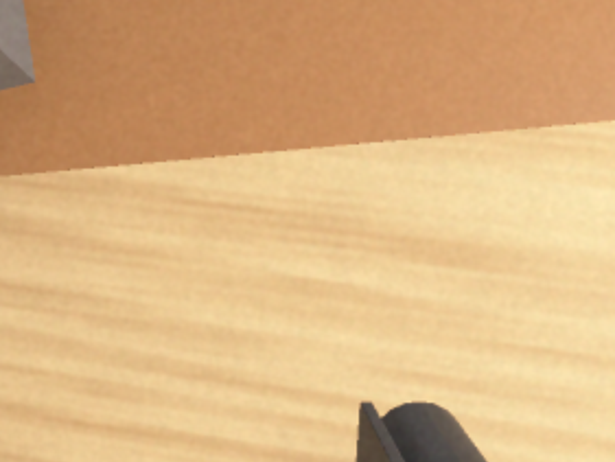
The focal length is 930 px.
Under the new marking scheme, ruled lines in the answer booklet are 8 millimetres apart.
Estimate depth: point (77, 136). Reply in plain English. The camera is separated from point (77, 136) by 289 millimetres.
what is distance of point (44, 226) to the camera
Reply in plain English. The depth of point (44, 226) is 285 millimetres.
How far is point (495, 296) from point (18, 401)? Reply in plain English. Going straight from point (495, 296) to point (18, 401) covers 145 millimetres.
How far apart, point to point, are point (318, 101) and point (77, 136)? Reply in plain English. Taking depth into account, point (318, 101) and point (77, 136) are 75 millimetres apart.
